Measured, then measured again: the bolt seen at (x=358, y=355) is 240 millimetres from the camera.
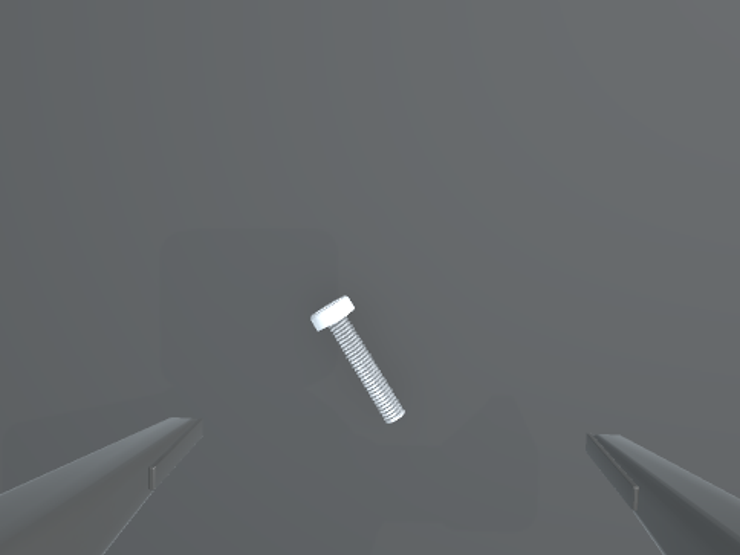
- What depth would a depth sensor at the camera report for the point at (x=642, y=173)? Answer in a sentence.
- The camera is 249 millimetres from the point at (x=642, y=173).
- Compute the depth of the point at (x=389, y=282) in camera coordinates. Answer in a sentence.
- The depth is 250 millimetres.
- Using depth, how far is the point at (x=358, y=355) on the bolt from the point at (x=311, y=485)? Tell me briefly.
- 61 millimetres
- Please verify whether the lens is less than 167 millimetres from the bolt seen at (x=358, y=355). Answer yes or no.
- No.
